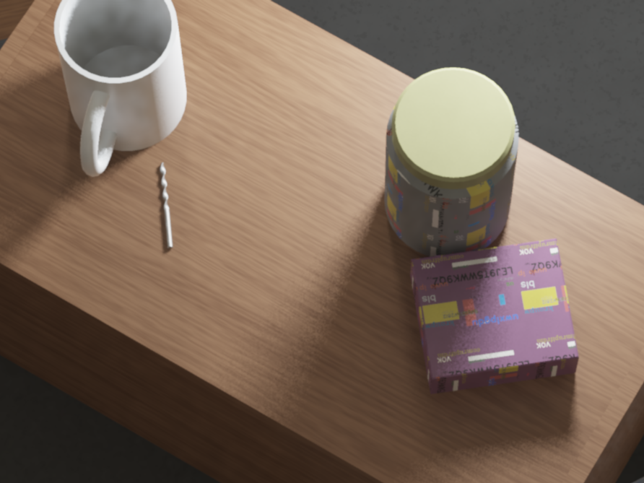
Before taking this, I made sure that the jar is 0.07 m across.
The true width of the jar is 0.07 m.
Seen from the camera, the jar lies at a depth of 1.67 m.
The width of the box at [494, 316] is 0.08 m.
